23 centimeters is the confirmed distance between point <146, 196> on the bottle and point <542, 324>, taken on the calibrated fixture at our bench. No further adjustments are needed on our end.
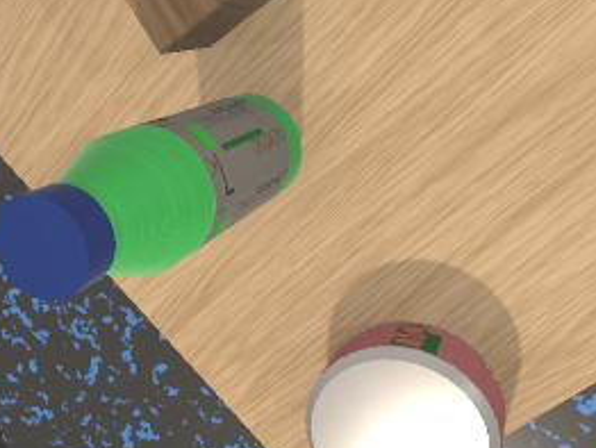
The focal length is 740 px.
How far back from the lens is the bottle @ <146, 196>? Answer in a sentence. That's 28 centimeters.
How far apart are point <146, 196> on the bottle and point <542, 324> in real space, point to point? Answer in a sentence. The answer is 23 centimeters.
